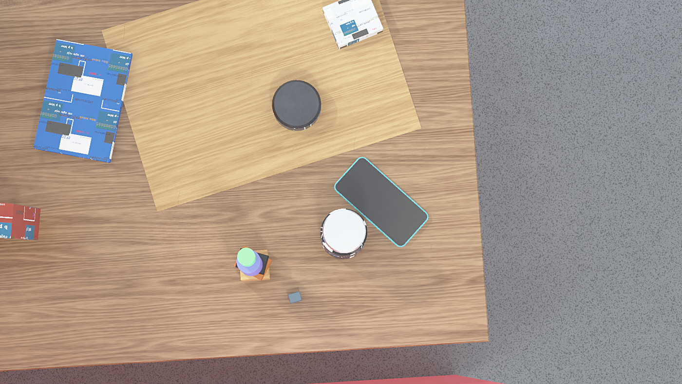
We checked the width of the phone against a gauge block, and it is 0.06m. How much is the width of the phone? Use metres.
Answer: 0.06m
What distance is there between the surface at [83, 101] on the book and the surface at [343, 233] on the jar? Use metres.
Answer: approx. 0.4m
